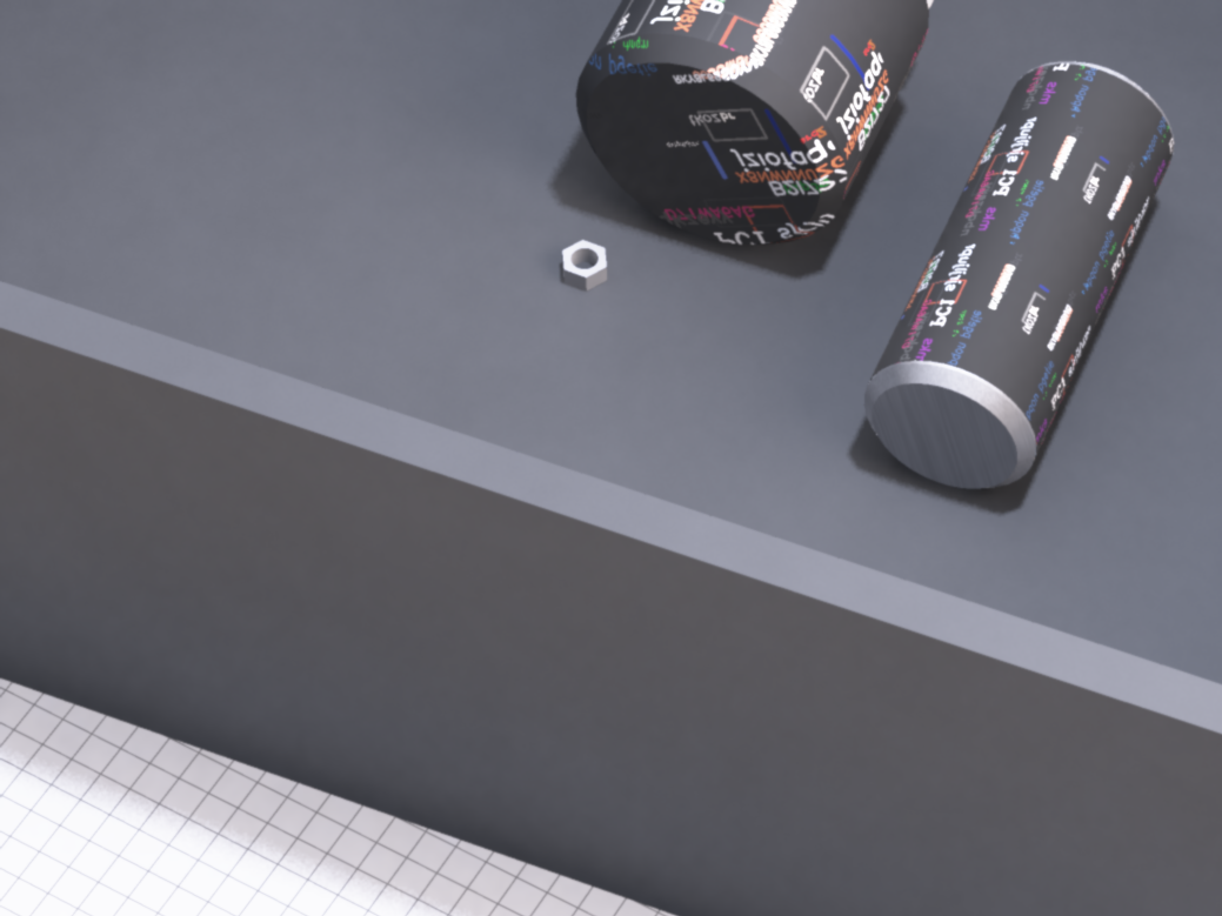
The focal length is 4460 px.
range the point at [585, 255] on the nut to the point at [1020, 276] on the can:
15 centimeters
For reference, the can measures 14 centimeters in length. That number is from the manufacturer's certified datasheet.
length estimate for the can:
14 centimeters
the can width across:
5 centimeters
